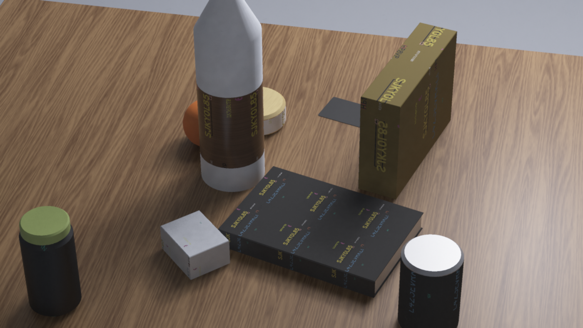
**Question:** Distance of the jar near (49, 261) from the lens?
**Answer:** 1.69m

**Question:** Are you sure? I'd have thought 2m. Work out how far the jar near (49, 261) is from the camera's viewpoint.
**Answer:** 1.69m

